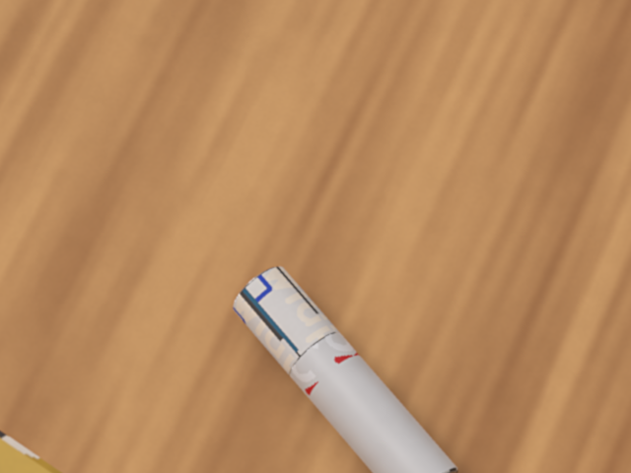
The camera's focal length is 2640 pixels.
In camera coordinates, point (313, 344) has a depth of 0.414 m.
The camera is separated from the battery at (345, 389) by 0.412 m.
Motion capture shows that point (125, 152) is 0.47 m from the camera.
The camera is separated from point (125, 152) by 0.47 m.
